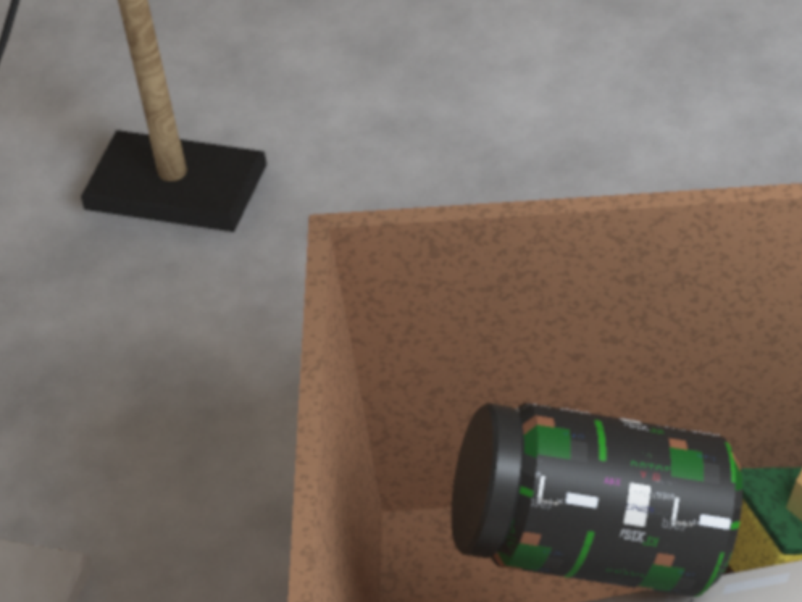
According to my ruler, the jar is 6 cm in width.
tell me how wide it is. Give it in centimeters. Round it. 6 cm
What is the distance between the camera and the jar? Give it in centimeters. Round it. Approximately 125 cm
